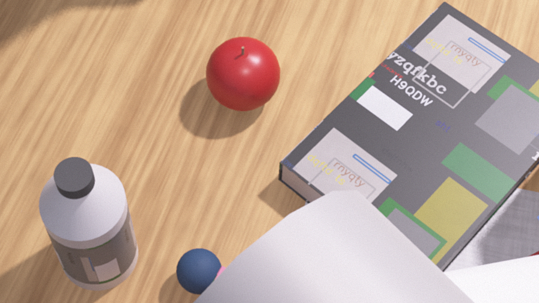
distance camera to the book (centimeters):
87.5
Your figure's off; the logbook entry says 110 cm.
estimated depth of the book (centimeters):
110
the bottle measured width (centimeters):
8.4
